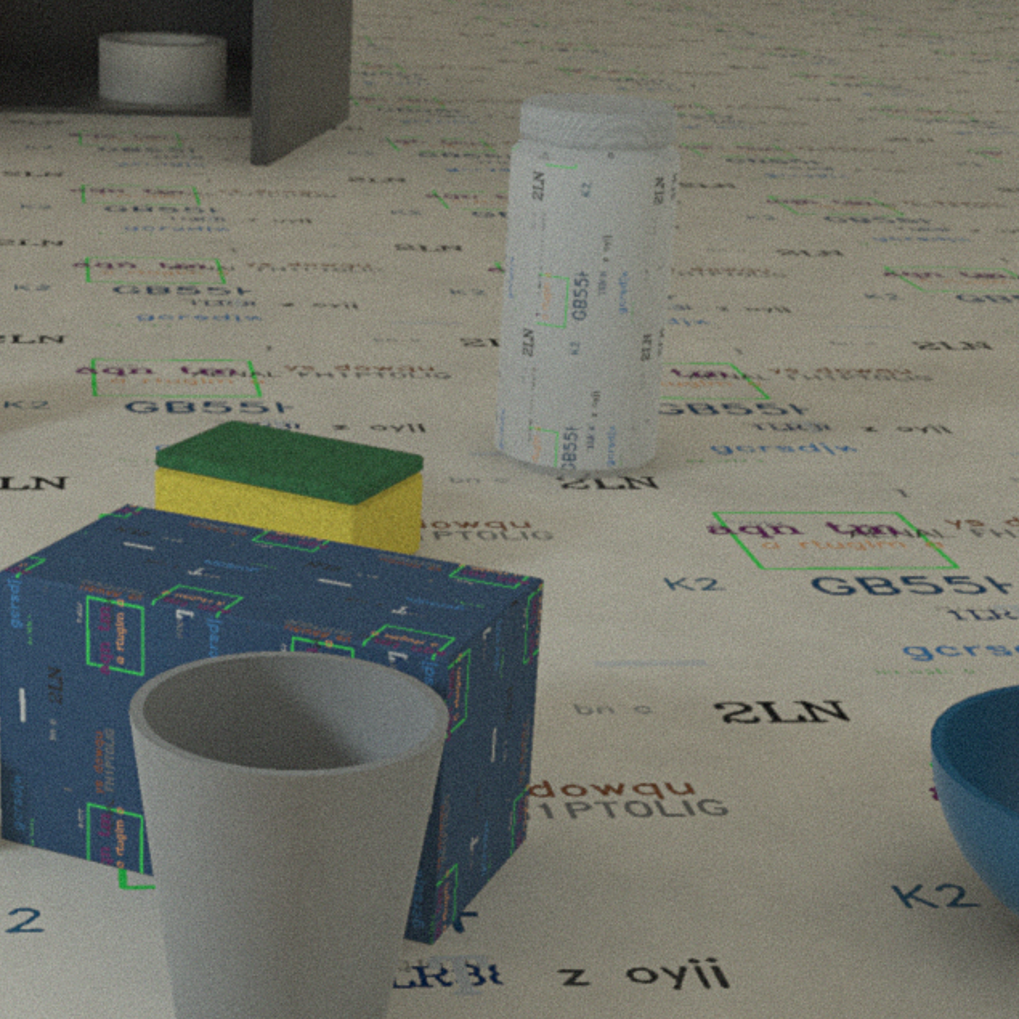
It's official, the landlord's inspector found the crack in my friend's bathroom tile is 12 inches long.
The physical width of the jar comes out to 3 inches.
